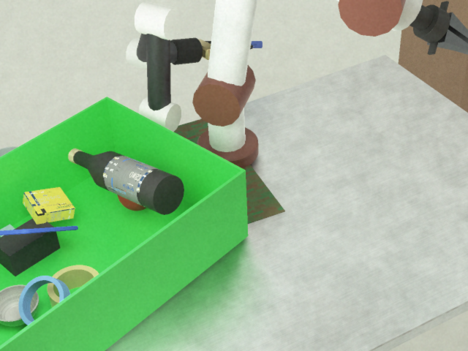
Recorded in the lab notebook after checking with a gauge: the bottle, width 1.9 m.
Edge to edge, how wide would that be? That 1.9 m doesn't fit this picture. I'd estimate 0.07 m.
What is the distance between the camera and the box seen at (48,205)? 1.58 m
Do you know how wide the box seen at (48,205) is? 0.08 m
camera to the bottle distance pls 1.49 m
